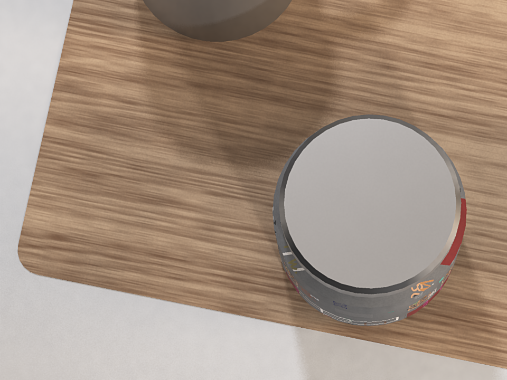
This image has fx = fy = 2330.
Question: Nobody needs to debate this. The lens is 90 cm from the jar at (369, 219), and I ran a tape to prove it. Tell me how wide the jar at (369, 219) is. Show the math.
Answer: Distance from the camera ≈ 90.0 cm (as stated)
Endpoints: (273, 196), (461, 243)
Span in the image = sqrt((461 - 273)^2 + (243 - 196)^2) = 194 px
Real span = distance from the camera * span in the image / focal length = 90.0 * 194 / 2330 = 7.5 cm
